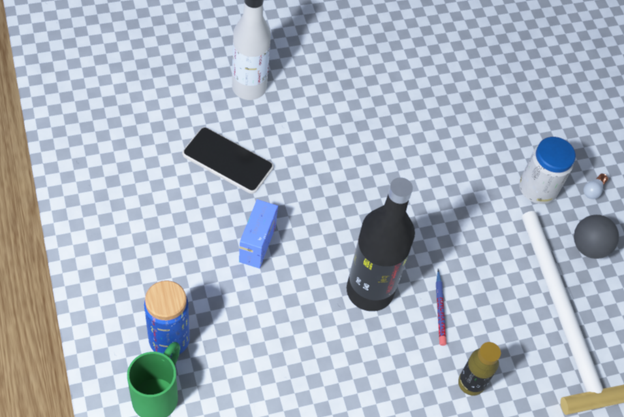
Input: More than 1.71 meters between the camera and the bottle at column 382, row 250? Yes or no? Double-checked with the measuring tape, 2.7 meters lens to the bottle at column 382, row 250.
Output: Yes
